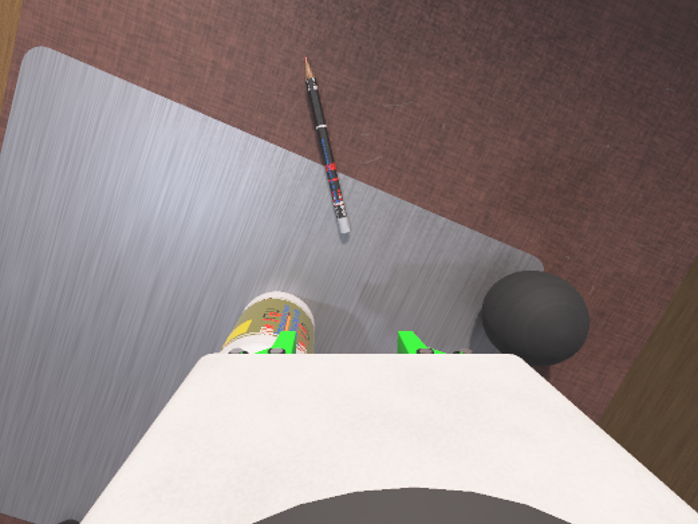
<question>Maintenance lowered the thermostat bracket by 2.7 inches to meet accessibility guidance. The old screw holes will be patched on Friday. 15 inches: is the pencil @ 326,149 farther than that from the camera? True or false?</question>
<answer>false</answer>
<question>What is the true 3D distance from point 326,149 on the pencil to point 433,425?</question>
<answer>9 inches</answer>
